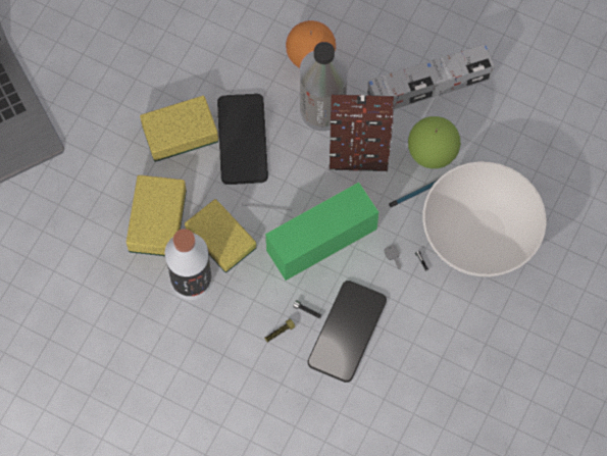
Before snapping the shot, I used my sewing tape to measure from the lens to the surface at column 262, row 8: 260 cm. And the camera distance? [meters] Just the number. 2.6
